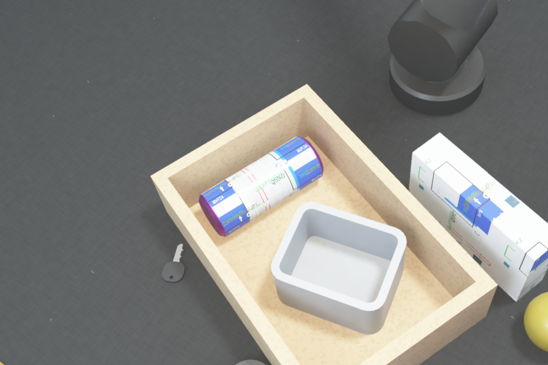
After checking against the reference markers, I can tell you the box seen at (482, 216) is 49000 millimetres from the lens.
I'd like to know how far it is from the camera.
49000 millimetres can't be right. It looks like about 663 millimetres.
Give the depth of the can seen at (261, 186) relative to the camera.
752 millimetres
